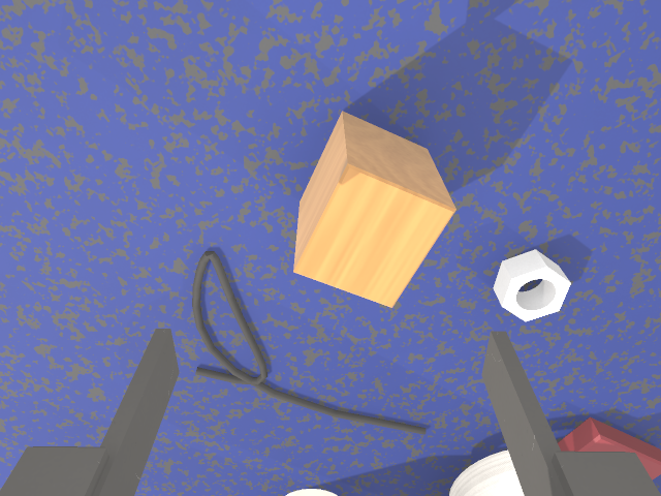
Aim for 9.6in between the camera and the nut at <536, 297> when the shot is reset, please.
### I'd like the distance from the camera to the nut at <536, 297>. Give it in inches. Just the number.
9

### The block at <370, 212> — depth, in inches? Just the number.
6

